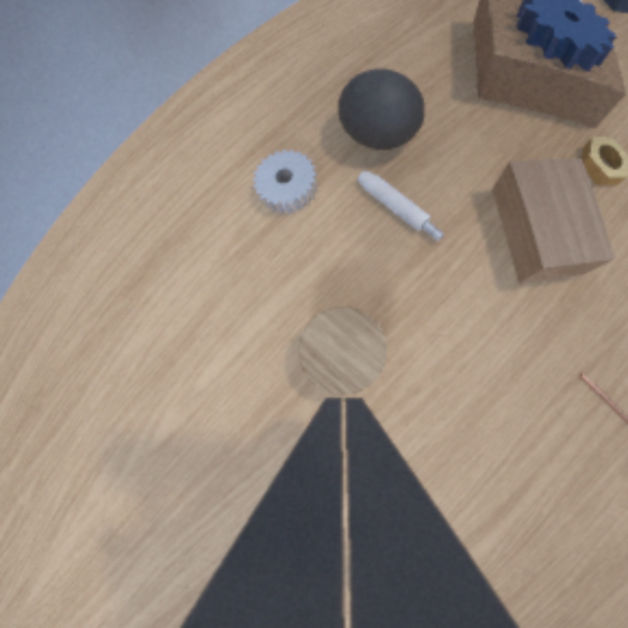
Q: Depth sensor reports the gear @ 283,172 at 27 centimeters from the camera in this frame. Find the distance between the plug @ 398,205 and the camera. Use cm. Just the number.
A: 25.7
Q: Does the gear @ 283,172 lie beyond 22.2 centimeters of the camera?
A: yes
